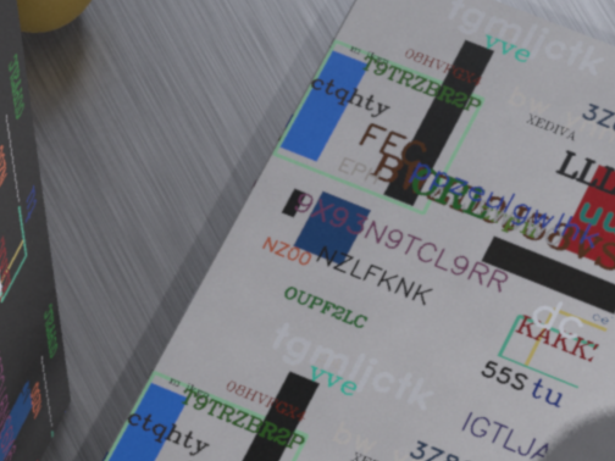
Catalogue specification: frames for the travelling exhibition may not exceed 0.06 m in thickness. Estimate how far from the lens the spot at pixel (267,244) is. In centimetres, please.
150

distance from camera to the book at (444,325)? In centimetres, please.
148

